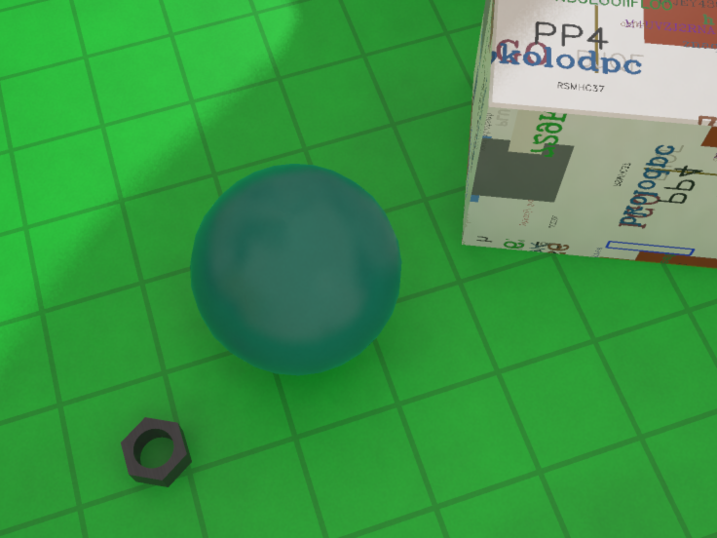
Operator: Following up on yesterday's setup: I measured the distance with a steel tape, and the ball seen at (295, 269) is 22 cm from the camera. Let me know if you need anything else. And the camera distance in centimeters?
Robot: 22
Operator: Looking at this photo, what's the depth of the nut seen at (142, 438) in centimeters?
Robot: 25.2
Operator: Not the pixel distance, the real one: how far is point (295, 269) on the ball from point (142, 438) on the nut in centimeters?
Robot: 7.2
